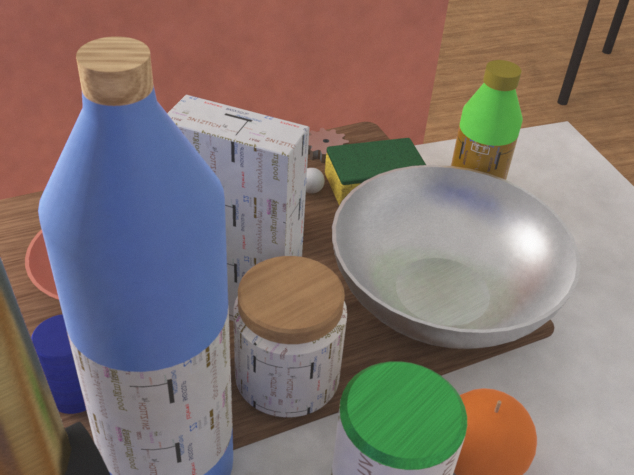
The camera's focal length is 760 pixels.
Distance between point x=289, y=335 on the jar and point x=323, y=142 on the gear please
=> Approx. 345 mm.
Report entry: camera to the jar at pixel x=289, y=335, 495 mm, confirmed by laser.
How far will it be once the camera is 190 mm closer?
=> 305 mm.
